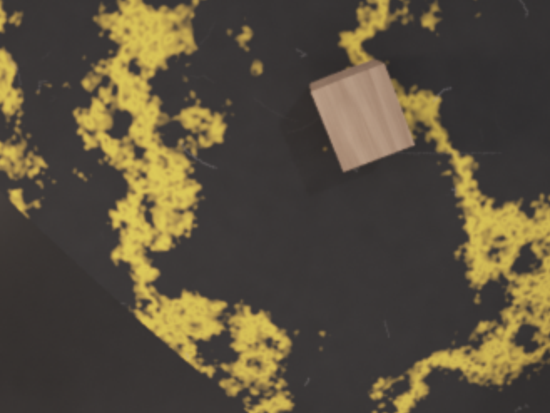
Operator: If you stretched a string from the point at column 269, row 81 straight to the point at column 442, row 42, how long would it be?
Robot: 88 millimeters
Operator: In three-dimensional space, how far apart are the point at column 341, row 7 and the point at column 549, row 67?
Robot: 111 millimeters
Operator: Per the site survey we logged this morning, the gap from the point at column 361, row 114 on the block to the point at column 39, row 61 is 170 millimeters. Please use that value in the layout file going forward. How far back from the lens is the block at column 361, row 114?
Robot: 258 millimeters
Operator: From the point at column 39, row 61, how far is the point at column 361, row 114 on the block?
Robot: 170 millimeters
